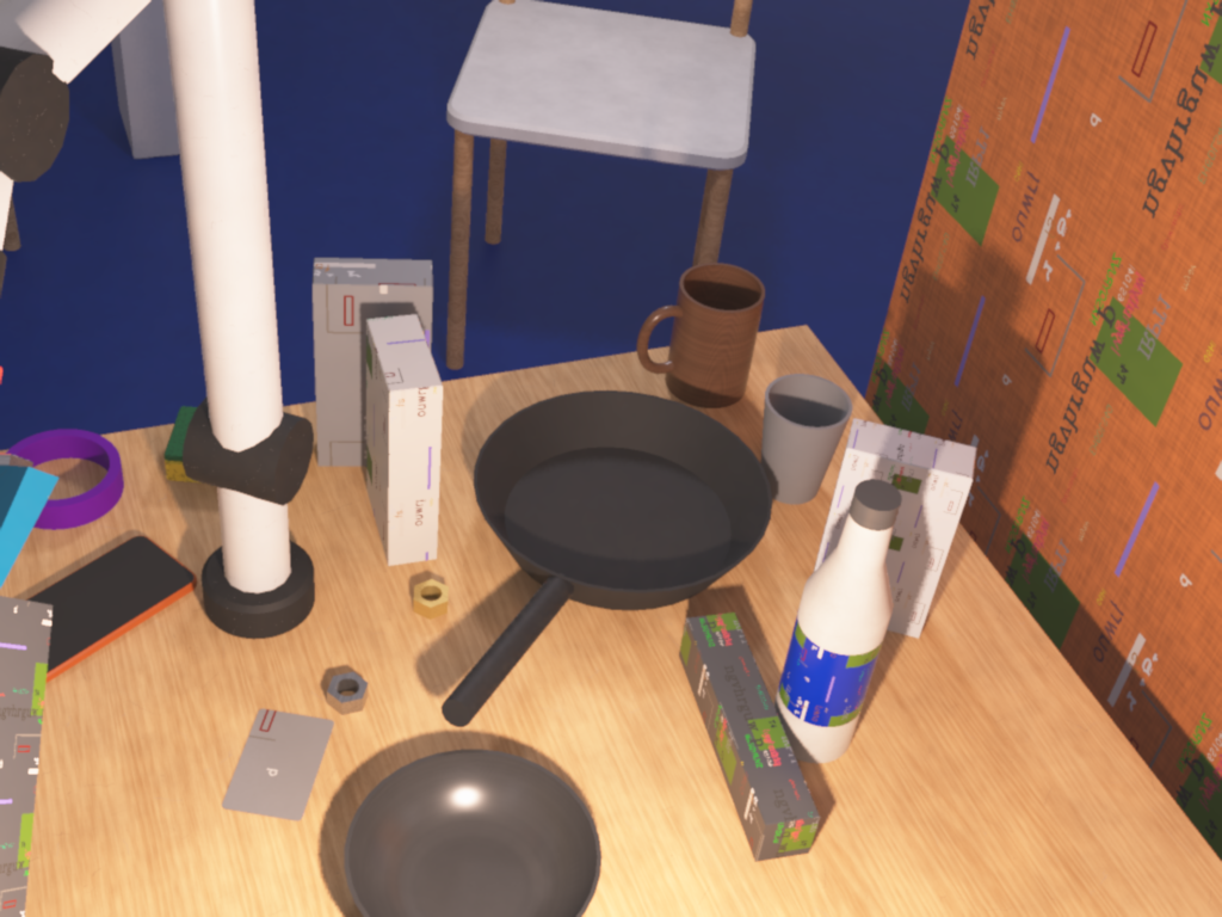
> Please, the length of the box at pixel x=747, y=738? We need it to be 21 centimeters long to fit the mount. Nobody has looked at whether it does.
18.8 centimeters
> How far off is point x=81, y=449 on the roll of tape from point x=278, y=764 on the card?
35.8 centimeters
